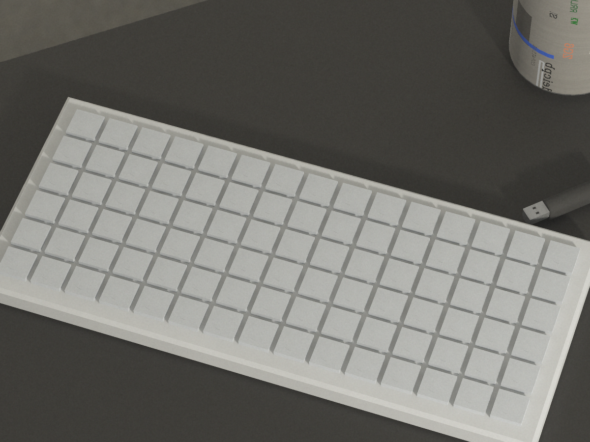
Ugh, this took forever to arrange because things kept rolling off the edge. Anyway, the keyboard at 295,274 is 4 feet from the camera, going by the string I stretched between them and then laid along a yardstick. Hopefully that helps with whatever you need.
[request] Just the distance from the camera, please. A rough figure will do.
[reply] 4 feet
